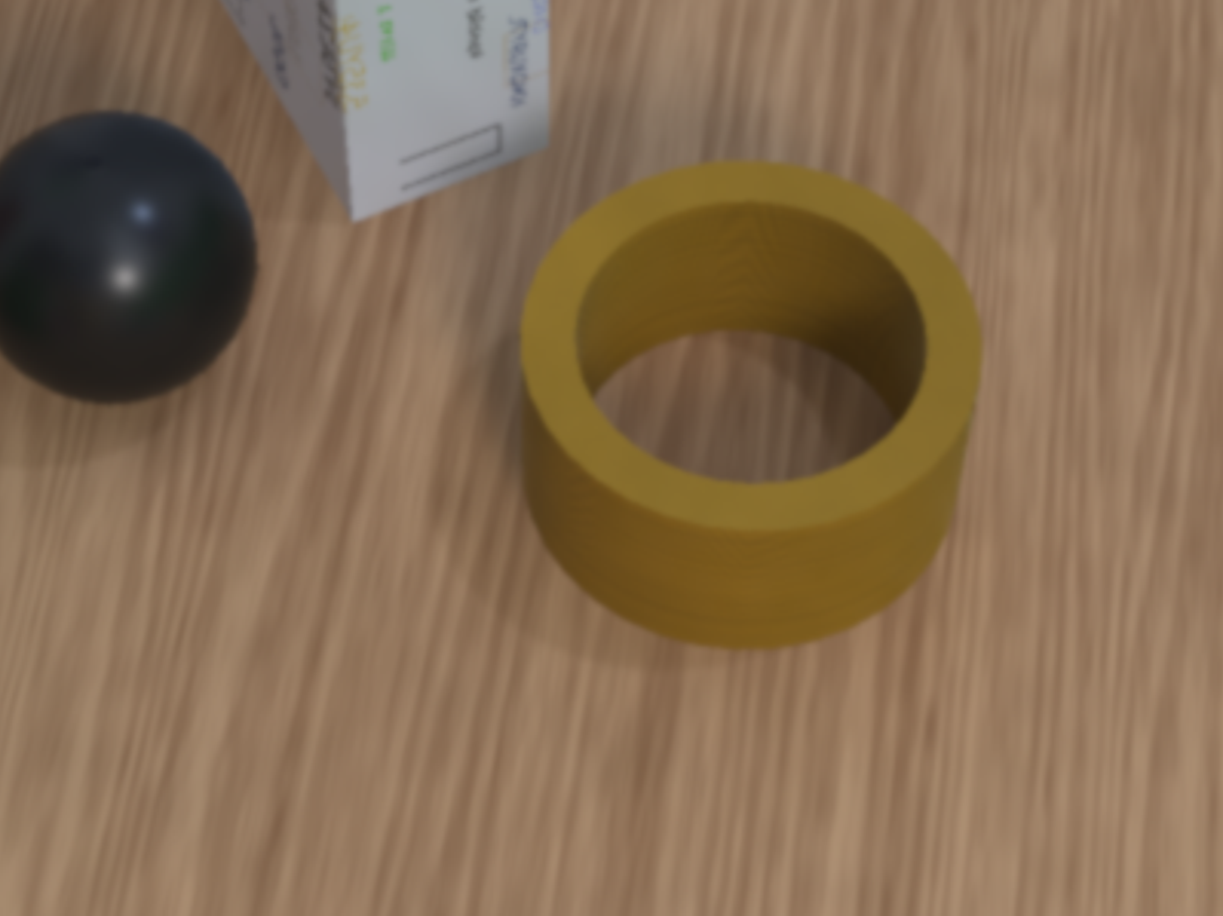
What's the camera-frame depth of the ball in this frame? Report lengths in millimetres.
695
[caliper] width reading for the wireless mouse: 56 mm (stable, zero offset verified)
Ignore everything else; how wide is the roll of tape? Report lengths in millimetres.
96
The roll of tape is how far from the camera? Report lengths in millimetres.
737
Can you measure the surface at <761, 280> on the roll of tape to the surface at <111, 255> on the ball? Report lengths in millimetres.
151
